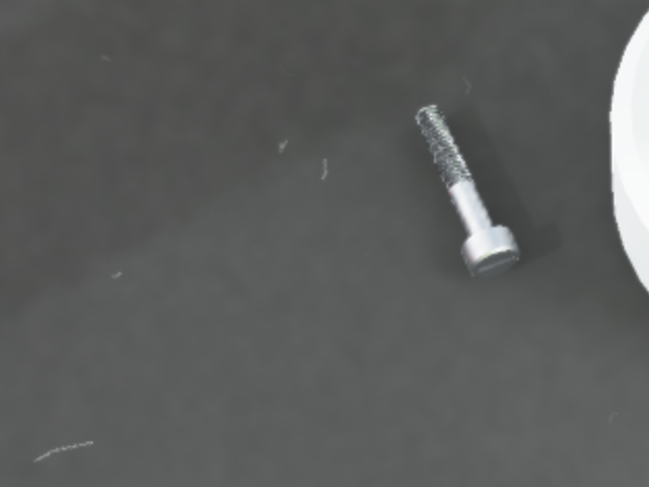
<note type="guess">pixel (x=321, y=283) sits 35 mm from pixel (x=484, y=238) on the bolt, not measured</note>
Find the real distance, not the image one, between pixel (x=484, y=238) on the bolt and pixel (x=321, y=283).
38 mm.

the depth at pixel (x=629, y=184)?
443 mm.

